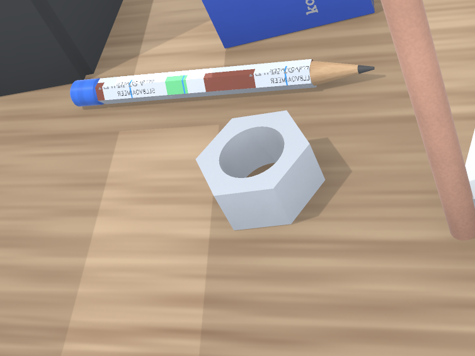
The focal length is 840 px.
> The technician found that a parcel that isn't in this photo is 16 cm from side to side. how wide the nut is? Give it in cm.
That'd be about 3.2 cm.
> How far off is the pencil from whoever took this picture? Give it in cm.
About 29.9 cm from the camera.
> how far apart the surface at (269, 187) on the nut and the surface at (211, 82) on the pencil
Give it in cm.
Close to 7.1 cm.
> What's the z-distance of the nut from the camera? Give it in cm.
The camera is 24 cm from the nut.
